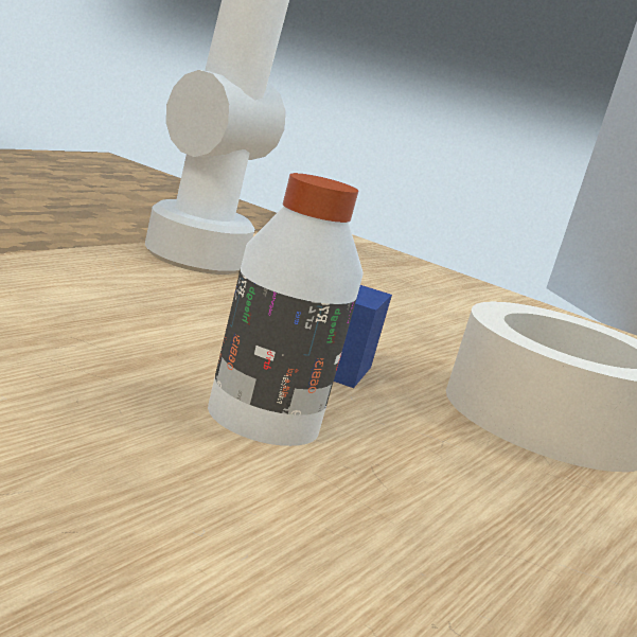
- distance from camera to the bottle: 38.5 centimeters
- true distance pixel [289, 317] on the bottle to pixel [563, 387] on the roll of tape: 15.5 centimeters
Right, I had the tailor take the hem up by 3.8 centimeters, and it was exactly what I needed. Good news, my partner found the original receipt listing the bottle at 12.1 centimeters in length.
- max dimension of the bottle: 12.1 centimeters
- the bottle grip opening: 5.2 centimeters
